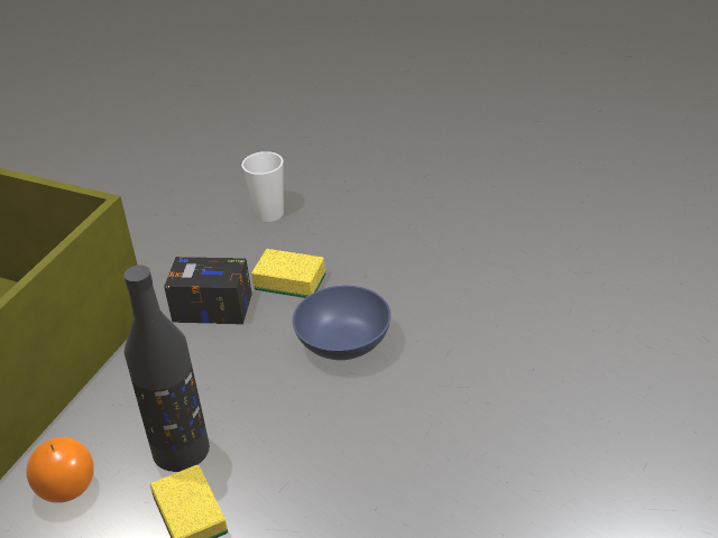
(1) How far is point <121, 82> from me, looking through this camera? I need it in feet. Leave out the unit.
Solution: 7.3
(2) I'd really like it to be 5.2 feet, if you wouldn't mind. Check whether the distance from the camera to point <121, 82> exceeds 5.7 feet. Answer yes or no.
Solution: yes
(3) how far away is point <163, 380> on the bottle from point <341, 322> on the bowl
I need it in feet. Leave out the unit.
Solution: 1.2
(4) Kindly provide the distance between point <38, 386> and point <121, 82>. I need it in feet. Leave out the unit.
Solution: 3.2
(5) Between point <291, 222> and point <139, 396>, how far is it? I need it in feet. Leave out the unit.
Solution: 1.9
